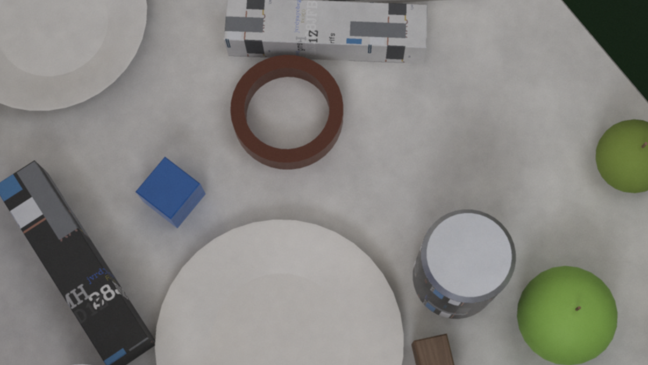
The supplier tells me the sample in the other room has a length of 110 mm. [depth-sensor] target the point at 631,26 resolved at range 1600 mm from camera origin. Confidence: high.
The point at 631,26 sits 1600 mm from the camera.
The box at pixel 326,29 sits 1173 mm from the camera.
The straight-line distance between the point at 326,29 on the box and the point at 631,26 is 632 mm.
